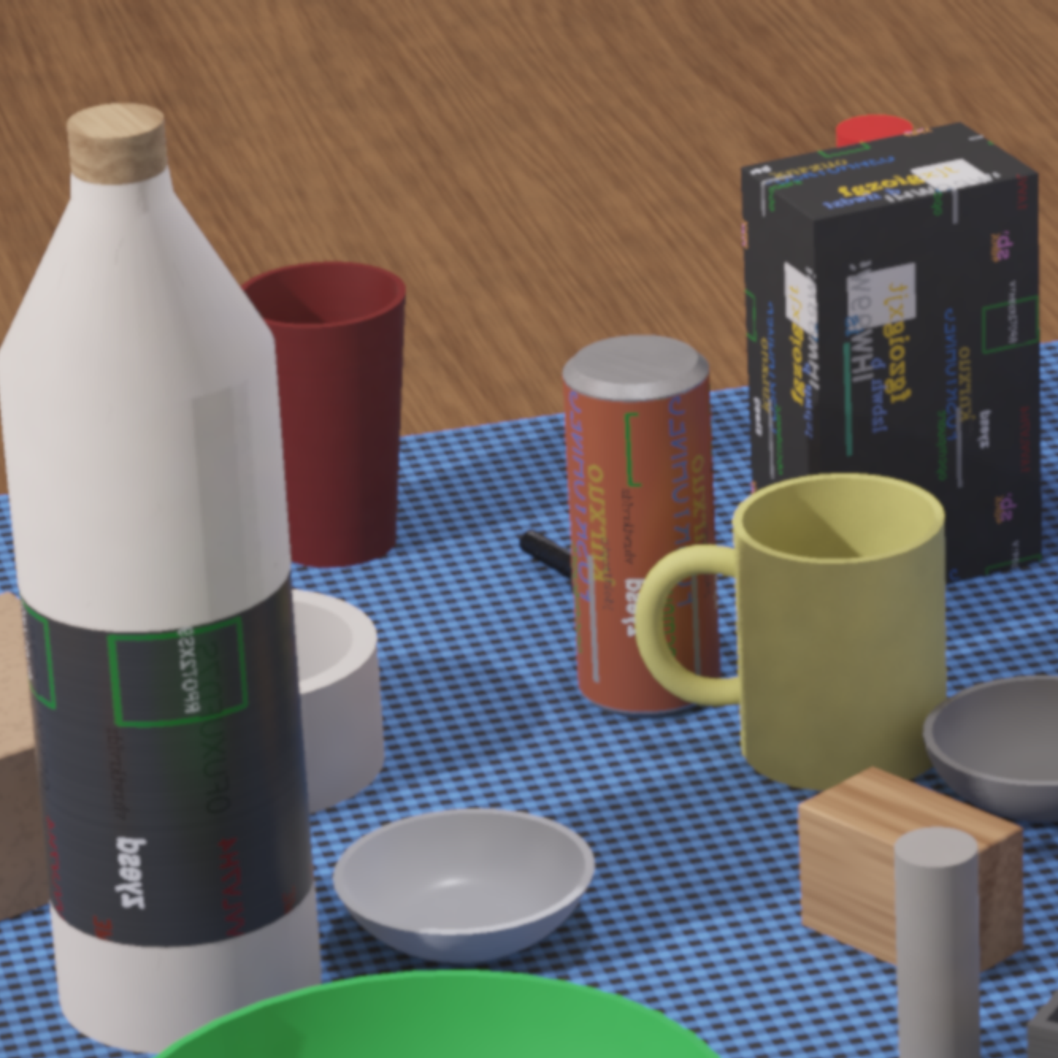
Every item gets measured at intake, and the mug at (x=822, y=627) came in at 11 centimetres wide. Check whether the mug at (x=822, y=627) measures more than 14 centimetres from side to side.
no

